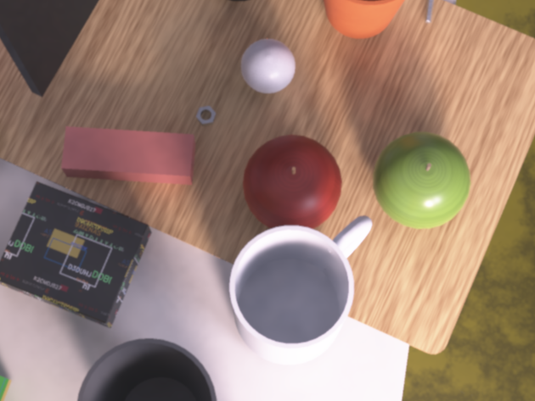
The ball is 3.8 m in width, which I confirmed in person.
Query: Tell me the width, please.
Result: 3.8 m can't be right. It looks like about 3.8 centimeters.
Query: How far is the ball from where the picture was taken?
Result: 84.9 centimeters.
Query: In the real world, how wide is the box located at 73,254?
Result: 8.9 centimeters.
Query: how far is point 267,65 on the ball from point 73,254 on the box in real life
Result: 19.2 centimeters.
